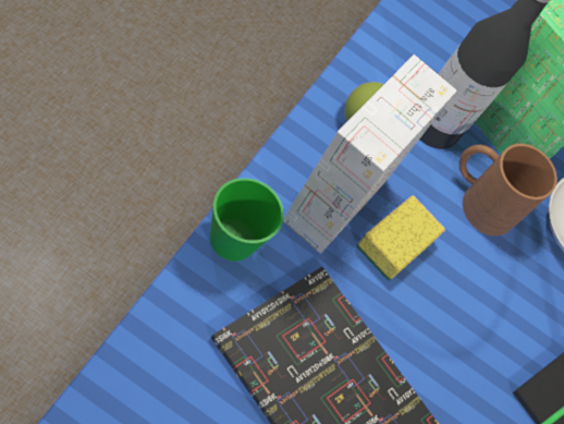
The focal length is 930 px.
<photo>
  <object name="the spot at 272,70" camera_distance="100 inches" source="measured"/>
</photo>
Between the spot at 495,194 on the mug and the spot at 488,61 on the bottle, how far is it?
7.4 inches
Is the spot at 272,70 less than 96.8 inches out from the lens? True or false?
False
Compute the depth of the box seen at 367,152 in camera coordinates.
42.2 inches
